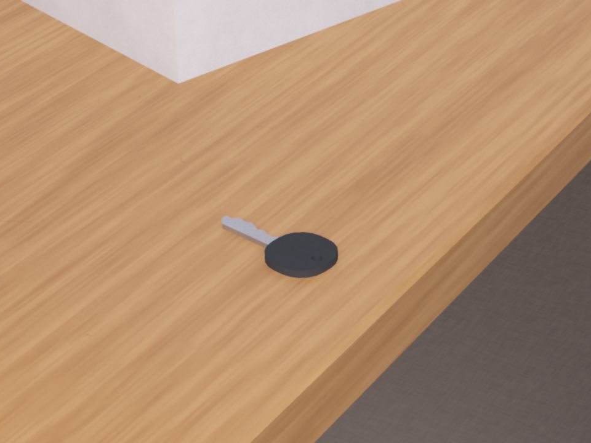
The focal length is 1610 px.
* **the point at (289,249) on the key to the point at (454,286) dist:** 2.7 inches
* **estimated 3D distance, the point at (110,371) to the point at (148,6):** 9.4 inches
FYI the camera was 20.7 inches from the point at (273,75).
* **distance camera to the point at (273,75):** 20.7 inches
